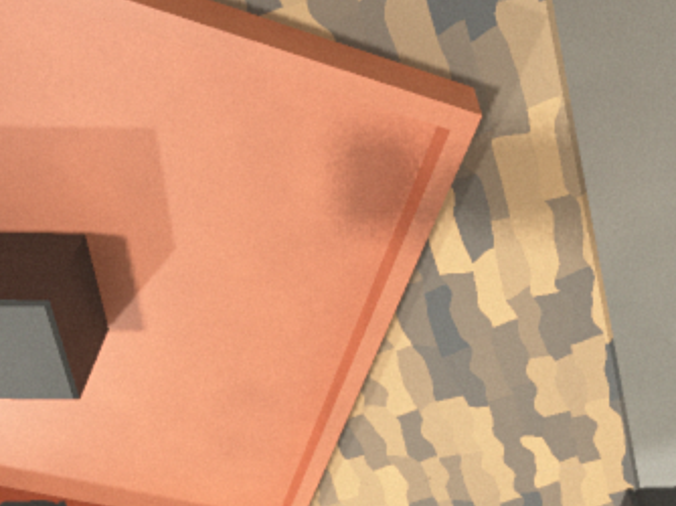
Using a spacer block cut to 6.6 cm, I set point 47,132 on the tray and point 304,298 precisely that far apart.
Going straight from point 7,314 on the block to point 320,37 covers 8.3 cm.
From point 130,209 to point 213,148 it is 2.5 cm.
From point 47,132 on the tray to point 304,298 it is 6.6 cm.
